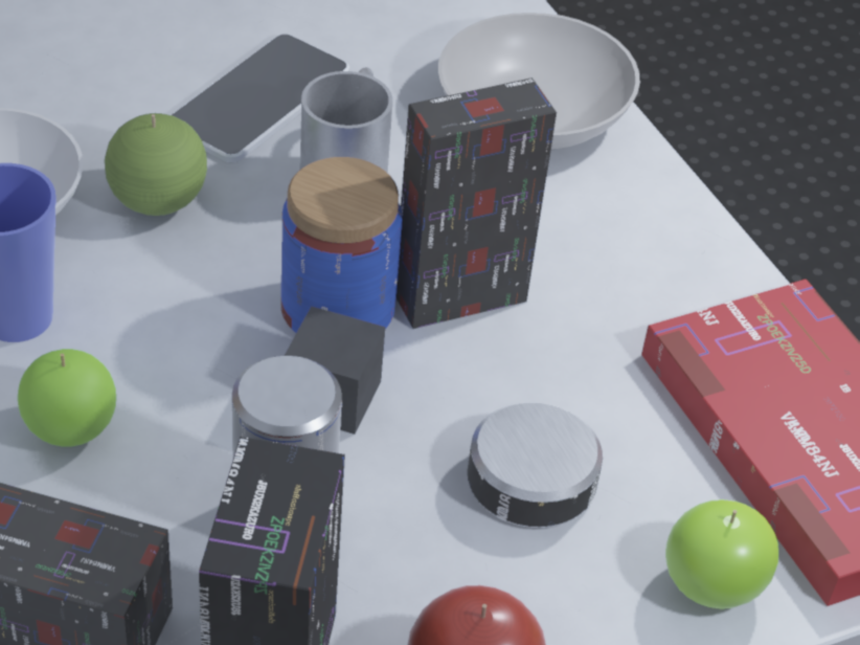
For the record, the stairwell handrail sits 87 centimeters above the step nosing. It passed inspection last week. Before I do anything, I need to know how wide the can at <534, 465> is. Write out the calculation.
Depth ≈ 116.3 cm
Opposite edges: (470, 452), (598, 478)
Size in pixels = sqrt((598 - 470)^2 + (478 - 452)^2) = 131 px
Focal length ≈ 1810 px
True size = depth * size in pixels / focal length = 116.3 * 131 / 1810 = 8.4 cm
